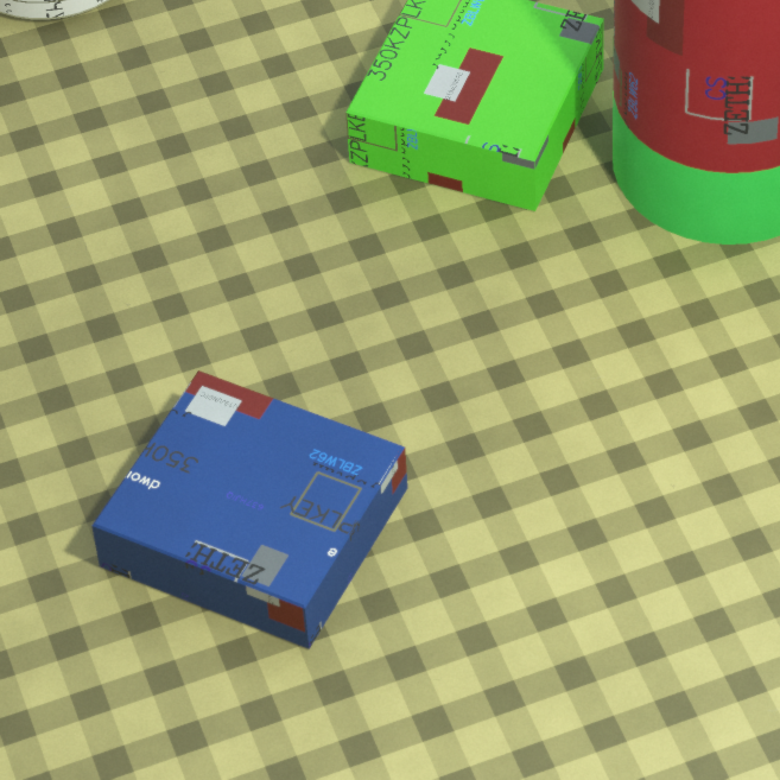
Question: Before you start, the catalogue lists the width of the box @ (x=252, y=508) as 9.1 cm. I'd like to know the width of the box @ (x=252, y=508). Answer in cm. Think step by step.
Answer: Actual span: about 9.1 cm (given)
No estimate is needed, so the answer is 9.1 cm.
